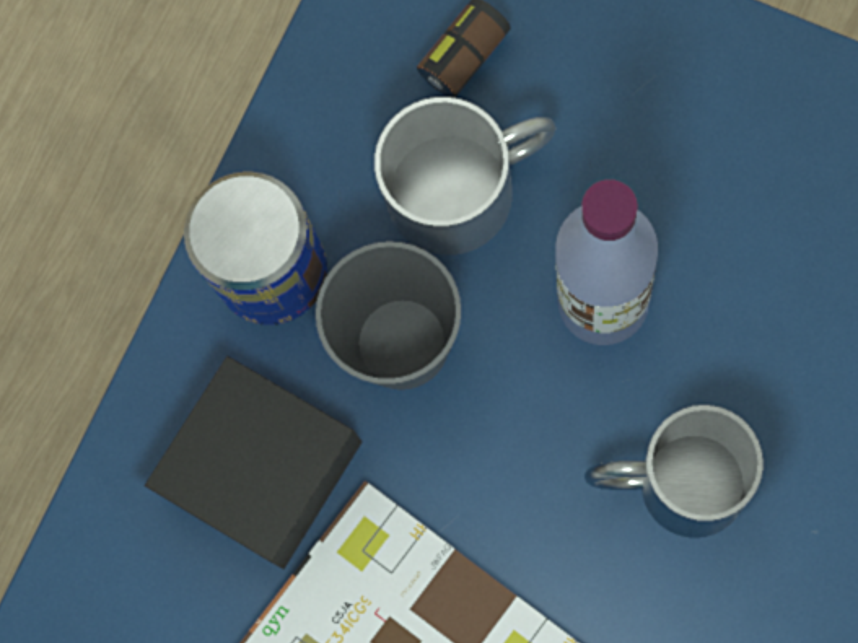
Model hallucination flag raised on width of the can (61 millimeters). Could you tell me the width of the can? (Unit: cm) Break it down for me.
Distance ≈ 115.3 cm
Edges: (204, 277), (308, 220)
Span in pixels = √((308 − 204)² + (277 − 220)²) = 119 px
Focal length ≈ 1920 px
Actual span = distance × span in pixels / focal length = 115.3 × 119 / 1920 = 7.1 cm
